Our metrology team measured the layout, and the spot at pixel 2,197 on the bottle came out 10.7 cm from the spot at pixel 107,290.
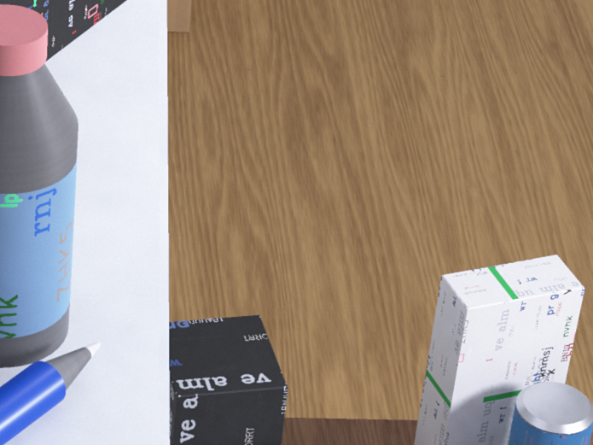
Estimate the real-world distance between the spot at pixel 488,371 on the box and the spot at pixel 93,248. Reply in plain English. It comes to 63.6 cm.
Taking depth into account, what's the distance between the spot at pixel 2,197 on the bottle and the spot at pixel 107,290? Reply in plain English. Using the given value, 10.7 cm.
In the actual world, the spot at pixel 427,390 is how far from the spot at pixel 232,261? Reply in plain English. Straight line: 155.7 cm.
